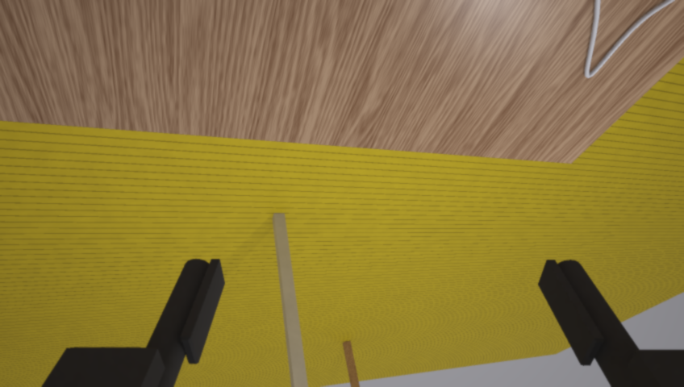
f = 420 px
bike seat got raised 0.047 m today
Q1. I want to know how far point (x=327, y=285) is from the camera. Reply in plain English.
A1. Maybe 2.385 m.

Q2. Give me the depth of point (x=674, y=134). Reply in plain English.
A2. 1.817 m or so.

